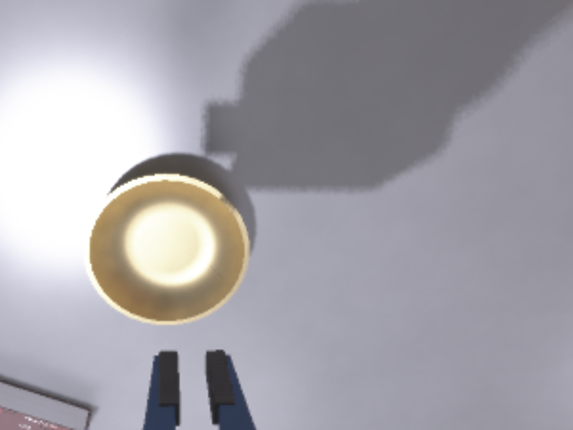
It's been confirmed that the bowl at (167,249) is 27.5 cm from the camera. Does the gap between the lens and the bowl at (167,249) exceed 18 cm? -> Yes
